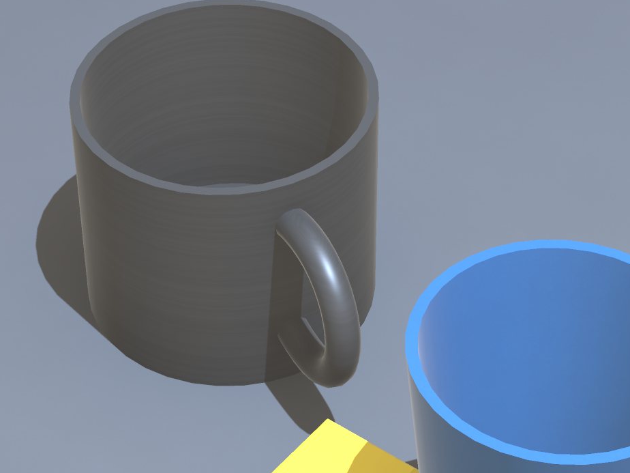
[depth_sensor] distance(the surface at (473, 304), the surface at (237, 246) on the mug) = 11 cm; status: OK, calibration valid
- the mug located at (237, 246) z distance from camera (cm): 72
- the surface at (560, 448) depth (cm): 68
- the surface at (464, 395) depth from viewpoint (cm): 65
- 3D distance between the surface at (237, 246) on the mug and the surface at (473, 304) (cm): 11
